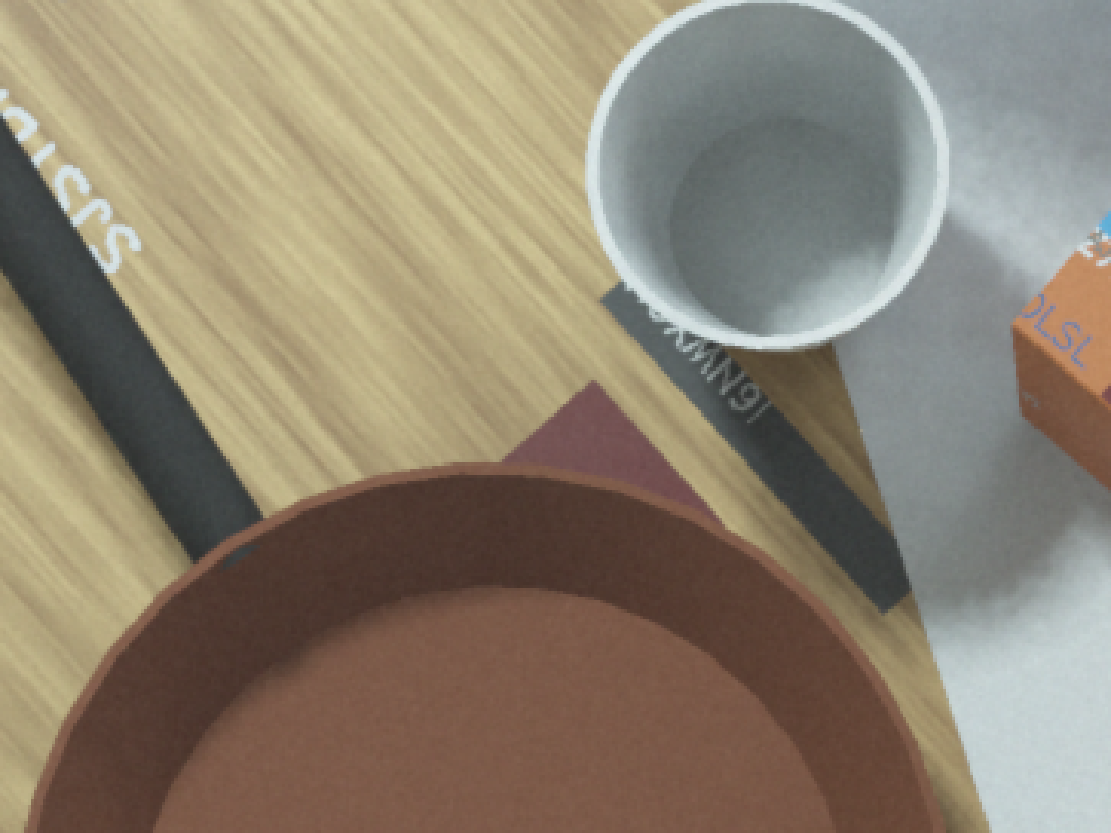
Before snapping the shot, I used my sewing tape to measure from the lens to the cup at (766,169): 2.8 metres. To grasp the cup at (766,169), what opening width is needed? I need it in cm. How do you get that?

Depth = 280.0 cm, as given
Endpoints: (606, 88), (929, 250)
Span in the image = sqrt((929 - 606)^2 + (250 - 88)^2) = 361 px
Focal length ≈ 11120 px
Actual span = depth * span in the image / focal length = 280.0 * 361 / 11120 = 9.1 cm
